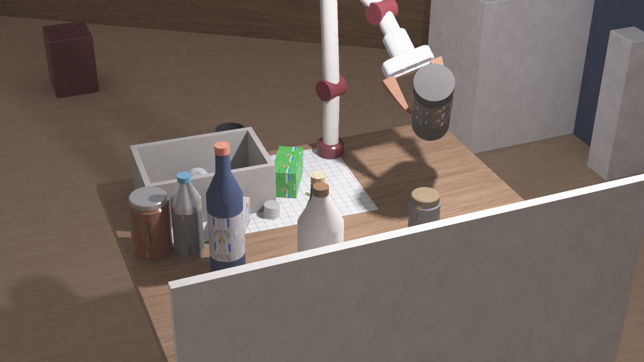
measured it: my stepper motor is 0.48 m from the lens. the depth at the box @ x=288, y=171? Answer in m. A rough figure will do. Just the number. 2.3
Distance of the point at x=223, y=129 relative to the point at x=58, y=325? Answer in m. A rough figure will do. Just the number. 1.1
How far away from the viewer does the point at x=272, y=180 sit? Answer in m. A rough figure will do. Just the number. 2.3
